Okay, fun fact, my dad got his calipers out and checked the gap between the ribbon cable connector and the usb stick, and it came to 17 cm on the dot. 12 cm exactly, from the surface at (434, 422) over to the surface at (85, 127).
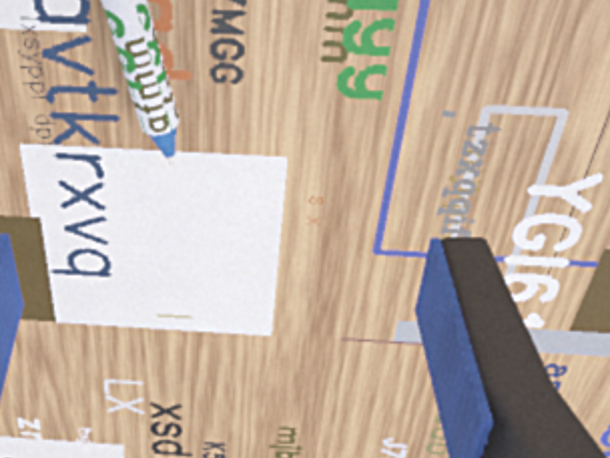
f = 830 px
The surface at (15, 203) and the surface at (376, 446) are 12 cm apart.
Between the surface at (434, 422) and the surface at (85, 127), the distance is 12 cm.
